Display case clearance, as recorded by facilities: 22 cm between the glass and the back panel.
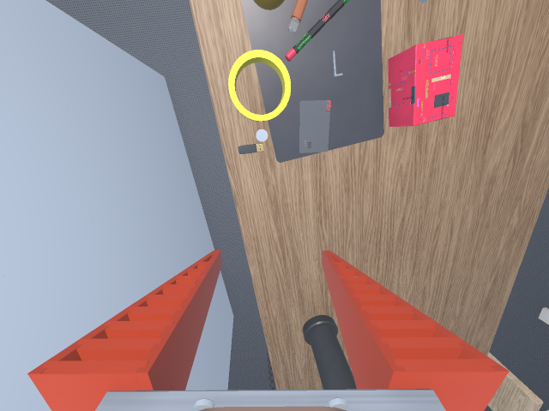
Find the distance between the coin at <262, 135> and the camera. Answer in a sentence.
Along the camera's viewing axis, the coin at <262, 135> is 35.1 cm out.
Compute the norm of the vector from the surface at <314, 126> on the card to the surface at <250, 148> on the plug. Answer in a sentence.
As the crow flies, the surface at <314, 126> on the card to the surface at <250, 148> on the plug is 11.9 cm.
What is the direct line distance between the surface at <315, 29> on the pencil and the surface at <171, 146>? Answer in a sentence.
The segment joining the surface at <315, 29> on the pencil and the surface at <171, 146> has a length of 85 cm.
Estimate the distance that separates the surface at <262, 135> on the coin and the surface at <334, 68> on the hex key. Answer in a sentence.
Measured point to point, the surface at <262, 135> on the coin and the surface at <334, 68> on the hex key are 15.8 cm apart.
